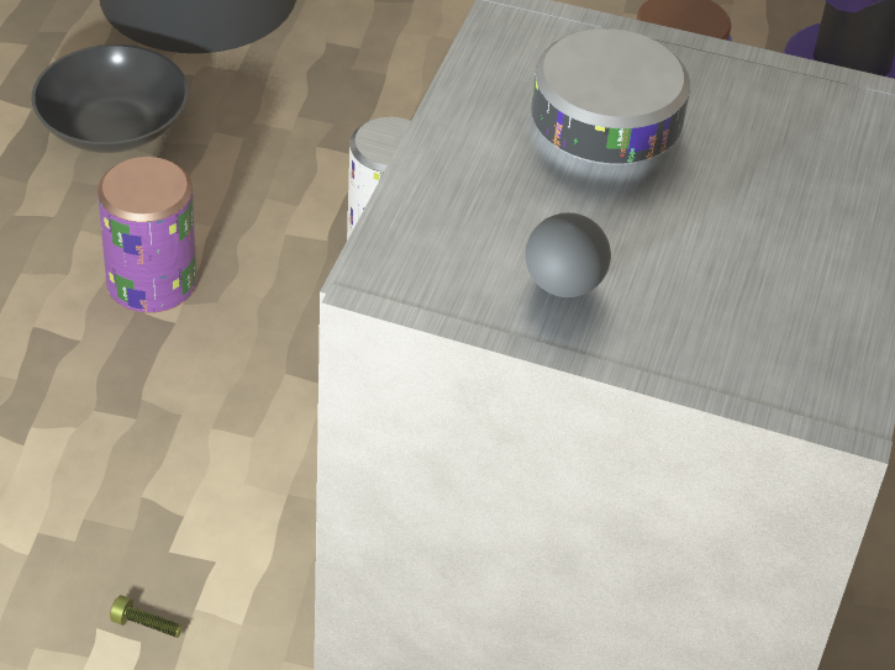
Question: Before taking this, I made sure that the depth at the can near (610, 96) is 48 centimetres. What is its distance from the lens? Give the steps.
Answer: Depth ≈ 48.0 cm, as given
So the depth is 48.0 cm.
